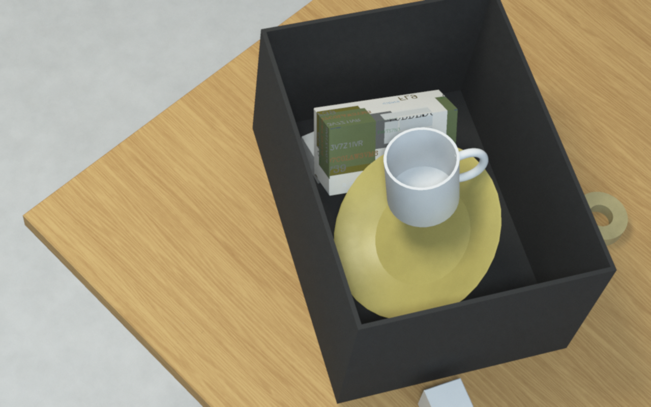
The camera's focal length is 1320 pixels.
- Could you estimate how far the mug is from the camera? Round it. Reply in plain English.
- The camera is 1.6 m from the mug.
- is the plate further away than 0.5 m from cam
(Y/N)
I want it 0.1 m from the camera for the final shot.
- Y
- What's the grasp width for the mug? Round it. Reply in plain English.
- The mug: about 0.1 m.
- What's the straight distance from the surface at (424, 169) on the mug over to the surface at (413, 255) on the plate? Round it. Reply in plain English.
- Approximately 0.1 m.
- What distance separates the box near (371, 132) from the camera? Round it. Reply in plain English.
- About 1.6 m.
